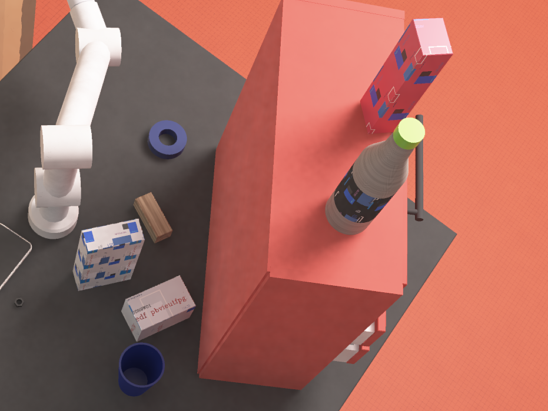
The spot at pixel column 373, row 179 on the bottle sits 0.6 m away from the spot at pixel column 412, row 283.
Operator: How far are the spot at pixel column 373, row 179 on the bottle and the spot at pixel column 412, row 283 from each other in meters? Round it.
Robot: 0.6
